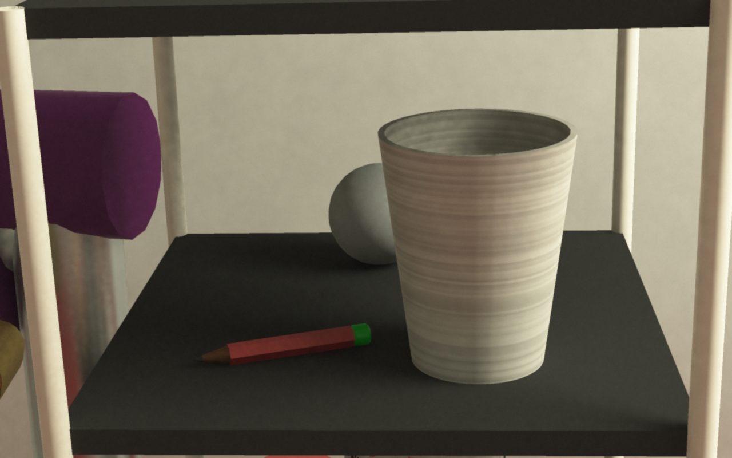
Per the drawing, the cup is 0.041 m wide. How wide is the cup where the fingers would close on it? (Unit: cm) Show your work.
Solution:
Actual size ≈ 4.1 cm (from the question)
No estimate is needed, so the answer is 4.1 cm.
